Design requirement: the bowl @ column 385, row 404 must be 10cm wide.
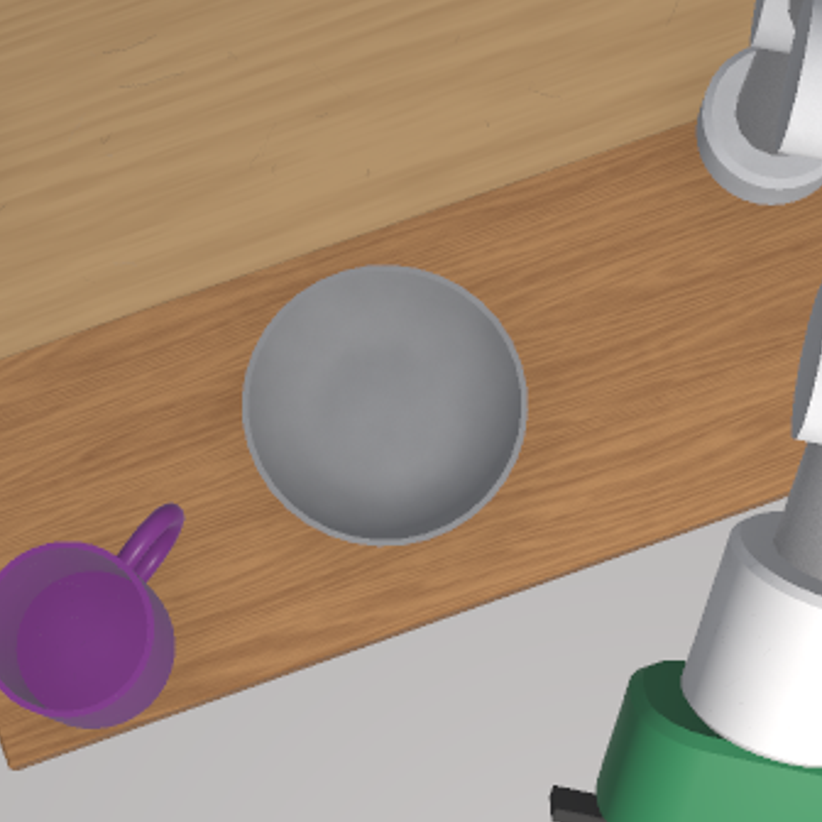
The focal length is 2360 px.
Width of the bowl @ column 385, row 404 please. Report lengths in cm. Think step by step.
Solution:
Distance ~ 111.3 cm
Opposite edges: (243, 404), (527, 404)
Apparent span = 527 - 243 = 284 px
True span = distance * apparent span / focal length = 111.3 * 284 / 2360 = 13.4 cm
